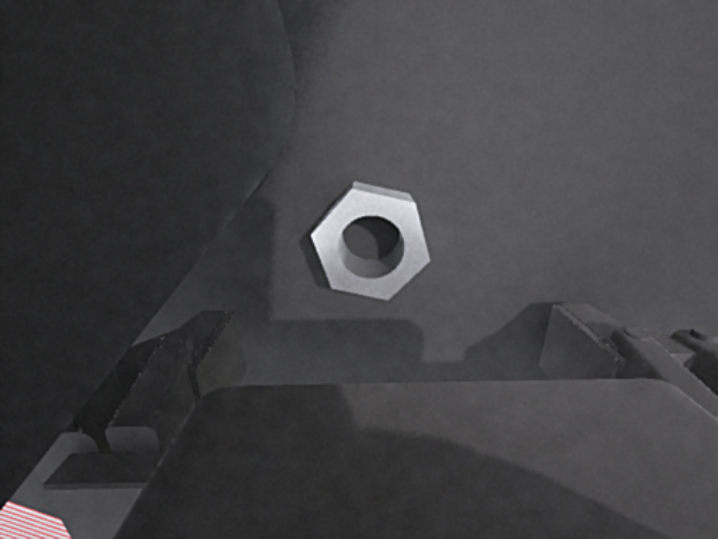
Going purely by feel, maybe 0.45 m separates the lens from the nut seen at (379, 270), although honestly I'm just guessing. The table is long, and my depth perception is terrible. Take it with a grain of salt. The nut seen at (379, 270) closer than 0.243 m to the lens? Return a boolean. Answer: True
